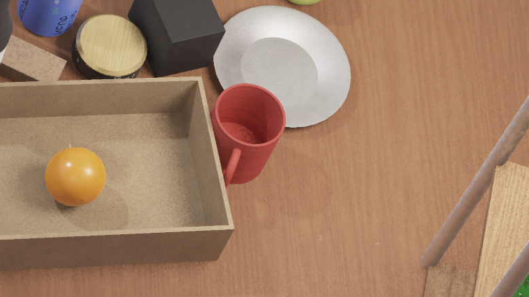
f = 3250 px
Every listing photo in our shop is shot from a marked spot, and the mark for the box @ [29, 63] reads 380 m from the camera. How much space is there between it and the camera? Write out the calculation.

380 m can't be right, so I'll go by the picture.
Real size ≈ 4.5 cm
Endpoints: (23, 81), (39, 48)
Size in pixels = sqrt((39 - 23)^2 + (81 - 48)^2) = 37 px
Distance from the camera = focal length * real size / size in pixels = 3250 * 4.5 / 37 = 395.3 cm
